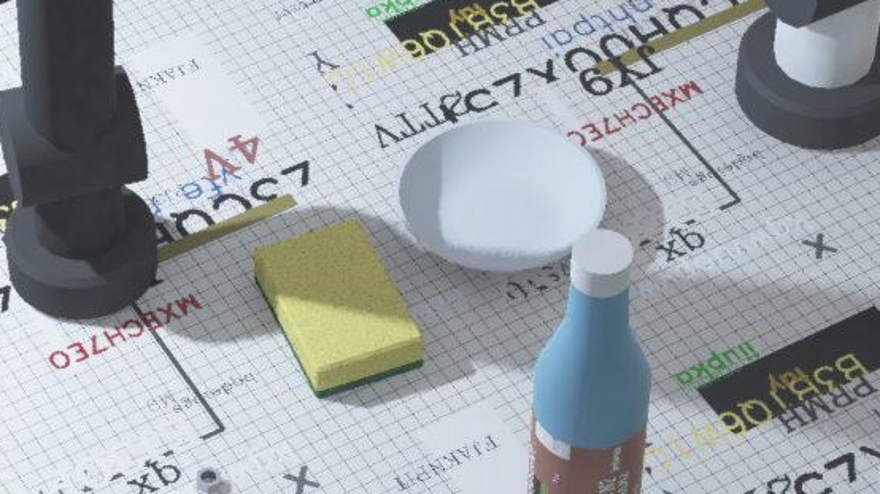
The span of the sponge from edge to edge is 0.07 m.
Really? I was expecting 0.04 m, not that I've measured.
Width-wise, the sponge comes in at 0.07 m.
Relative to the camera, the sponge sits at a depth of 1.86 m.
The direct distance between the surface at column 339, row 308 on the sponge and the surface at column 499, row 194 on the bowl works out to 0.15 m.
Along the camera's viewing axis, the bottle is 1.66 m out.
